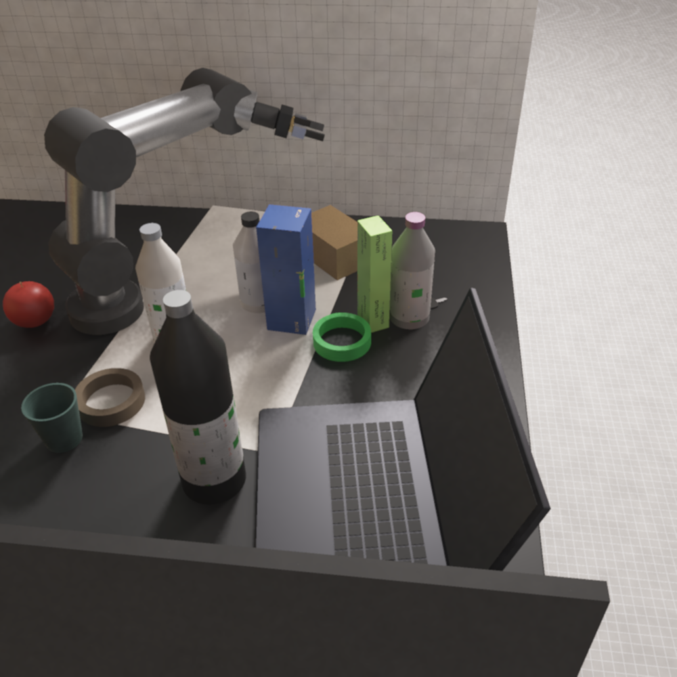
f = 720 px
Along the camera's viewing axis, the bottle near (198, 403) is 832 mm out.
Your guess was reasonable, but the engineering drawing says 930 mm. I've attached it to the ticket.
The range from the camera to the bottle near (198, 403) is 930 mm.
